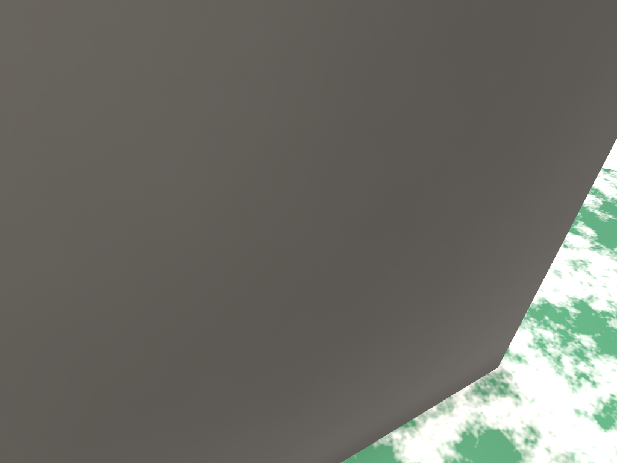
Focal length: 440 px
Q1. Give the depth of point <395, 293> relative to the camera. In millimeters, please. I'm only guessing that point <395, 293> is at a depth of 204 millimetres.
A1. Somewhere near 242 millimetres.

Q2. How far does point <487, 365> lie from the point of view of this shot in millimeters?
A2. I'd say 406 millimetres.

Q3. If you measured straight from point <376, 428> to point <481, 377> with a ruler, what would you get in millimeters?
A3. Roughly 130 millimetres in a straight line.

